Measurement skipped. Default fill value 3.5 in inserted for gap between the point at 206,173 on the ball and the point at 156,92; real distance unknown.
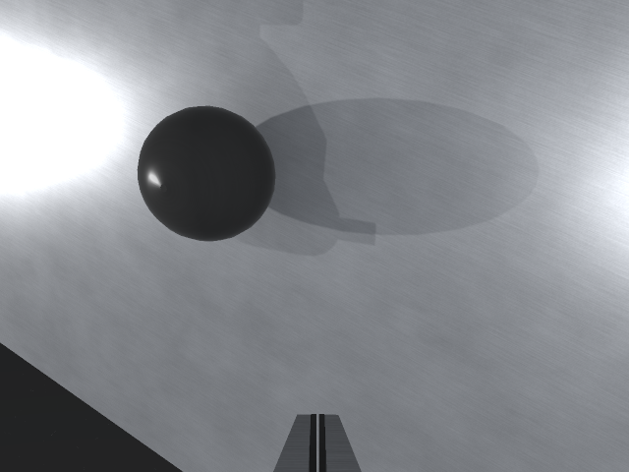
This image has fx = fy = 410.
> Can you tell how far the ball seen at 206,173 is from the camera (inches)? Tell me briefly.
Around 7 in.
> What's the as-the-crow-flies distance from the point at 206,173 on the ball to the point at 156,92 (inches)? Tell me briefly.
I'd say 4 in.
